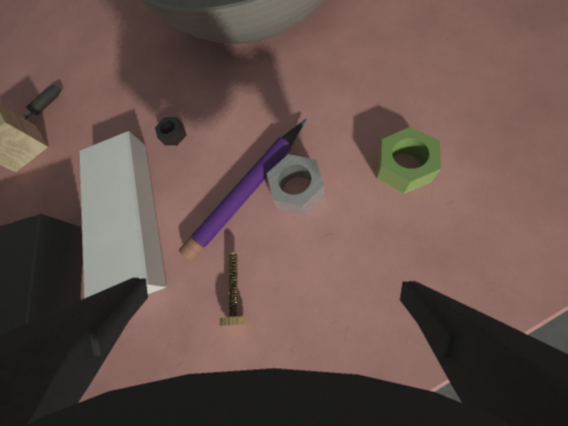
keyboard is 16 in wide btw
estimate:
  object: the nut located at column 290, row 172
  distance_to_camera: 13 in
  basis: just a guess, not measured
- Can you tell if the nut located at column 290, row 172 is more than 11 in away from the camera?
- No
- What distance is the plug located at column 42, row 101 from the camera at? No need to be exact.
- Around 10 in
